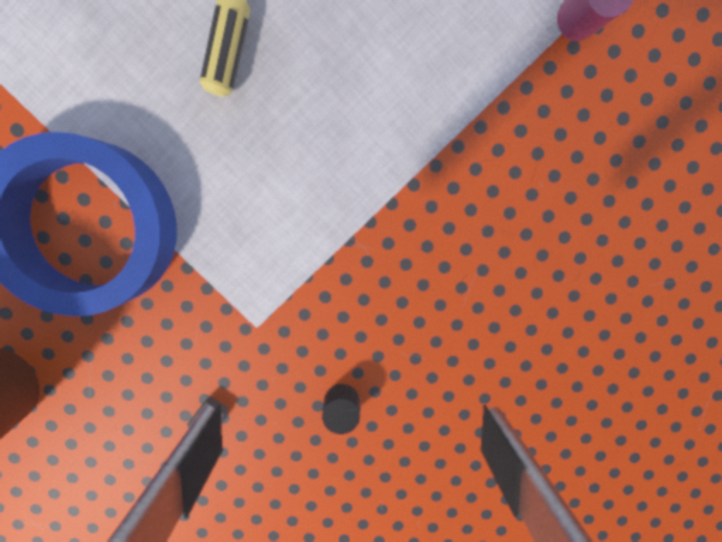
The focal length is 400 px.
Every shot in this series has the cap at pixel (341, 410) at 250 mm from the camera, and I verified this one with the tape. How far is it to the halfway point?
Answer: 125 mm.
